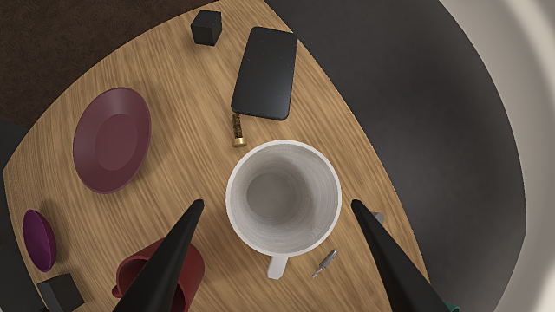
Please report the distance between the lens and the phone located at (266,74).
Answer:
258 mm.
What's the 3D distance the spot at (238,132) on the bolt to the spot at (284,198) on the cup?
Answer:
97 mm.
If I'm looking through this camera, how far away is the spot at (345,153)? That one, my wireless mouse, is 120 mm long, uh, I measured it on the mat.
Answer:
266 mm.
